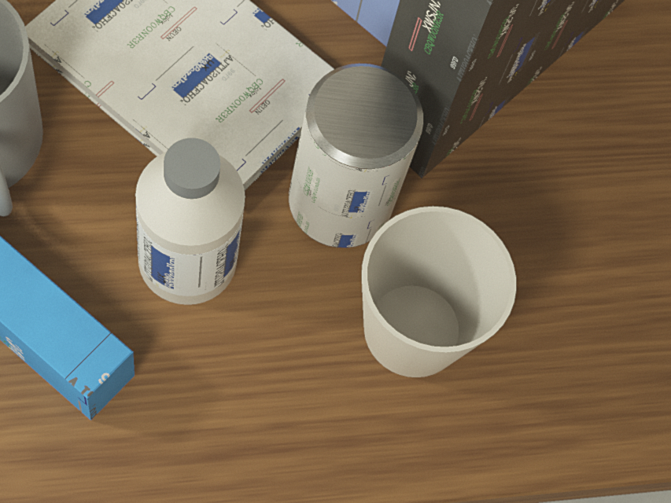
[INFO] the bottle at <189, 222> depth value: 761 millimeters
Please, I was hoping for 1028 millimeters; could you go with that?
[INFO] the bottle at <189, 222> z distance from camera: 761 millimeters
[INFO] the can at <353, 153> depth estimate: 771 millimeters
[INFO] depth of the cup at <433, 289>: 872 millimeters
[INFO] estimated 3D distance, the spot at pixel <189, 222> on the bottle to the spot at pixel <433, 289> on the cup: 183 millimeters
